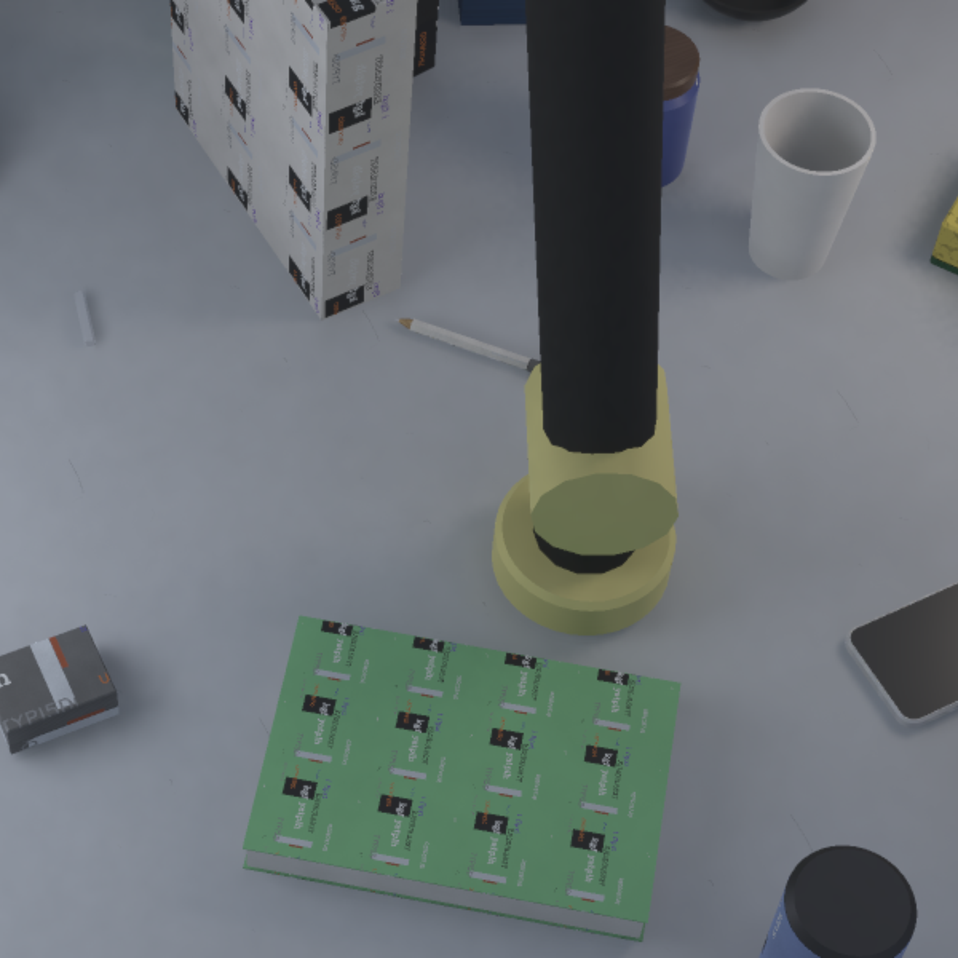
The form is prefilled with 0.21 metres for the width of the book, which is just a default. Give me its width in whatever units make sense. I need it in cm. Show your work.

Distance ≈ 139.2 cm
Edges: (441, 905), (488, 649)
Size in pixels = sqrt((488 - 441)^2 + (905 - 649)^2) = 260 px
Focal length ≈ 2500 px
True size = distance * size in pixels / focal length = 139.2 * 260 / 2500 = 14.5 cm
